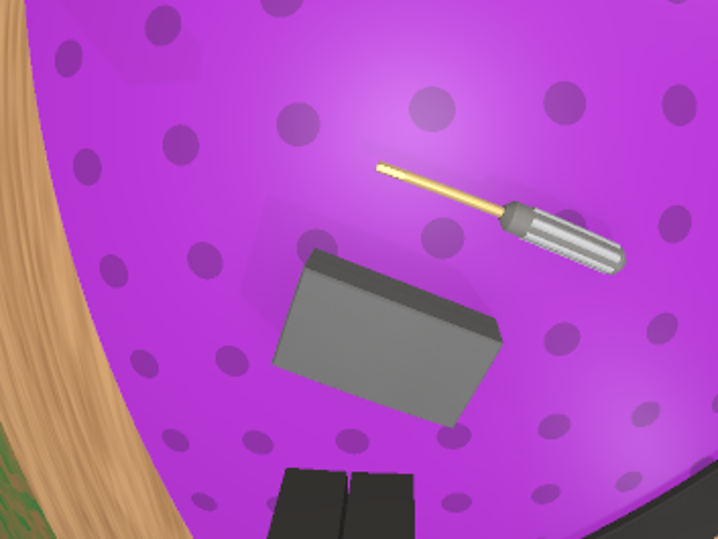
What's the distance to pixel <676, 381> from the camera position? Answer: The depth is 191mm.
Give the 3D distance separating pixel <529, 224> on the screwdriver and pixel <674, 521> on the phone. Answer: About 213mm apart.
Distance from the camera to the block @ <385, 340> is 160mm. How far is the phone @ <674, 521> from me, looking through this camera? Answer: It's 200mm away.
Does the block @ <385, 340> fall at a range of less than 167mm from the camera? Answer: Yes.
